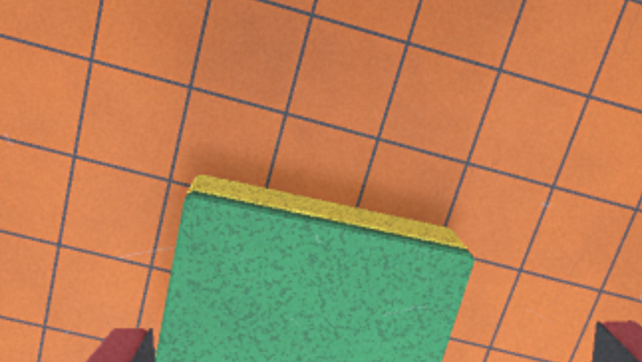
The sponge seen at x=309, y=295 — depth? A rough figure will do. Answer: Approx. 22 cm.
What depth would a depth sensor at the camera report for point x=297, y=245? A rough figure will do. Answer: Approx. 21 cm.
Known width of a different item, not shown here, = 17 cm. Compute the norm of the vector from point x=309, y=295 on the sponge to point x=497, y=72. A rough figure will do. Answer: Approx. 9 cm.
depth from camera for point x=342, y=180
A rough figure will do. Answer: Approx. 24 cm.
